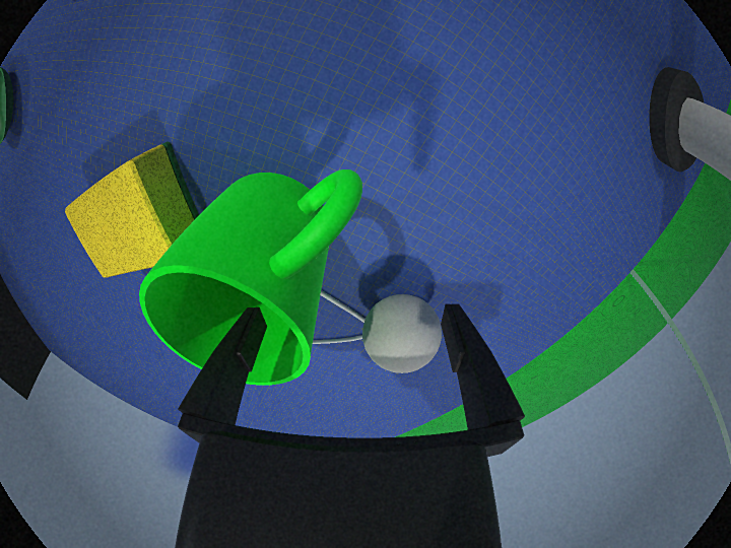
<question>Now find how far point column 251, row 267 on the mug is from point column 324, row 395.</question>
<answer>about 29 centimeters</answer>
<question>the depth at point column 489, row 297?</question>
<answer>about 20.1 centimeters</answer>
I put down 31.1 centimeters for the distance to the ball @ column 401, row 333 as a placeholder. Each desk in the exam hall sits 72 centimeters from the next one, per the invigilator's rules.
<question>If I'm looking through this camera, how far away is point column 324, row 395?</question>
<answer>about 31.9 centimeters</answer>
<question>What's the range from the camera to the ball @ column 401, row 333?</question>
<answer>about 15.5 centimeters</answer>
